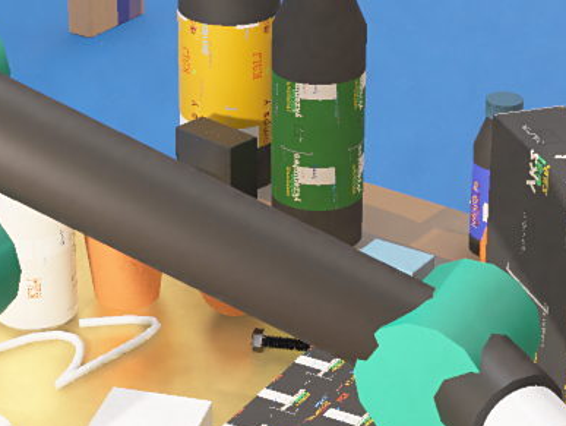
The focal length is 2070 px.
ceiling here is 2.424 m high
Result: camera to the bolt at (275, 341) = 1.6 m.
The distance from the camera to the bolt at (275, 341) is 1.6 m.
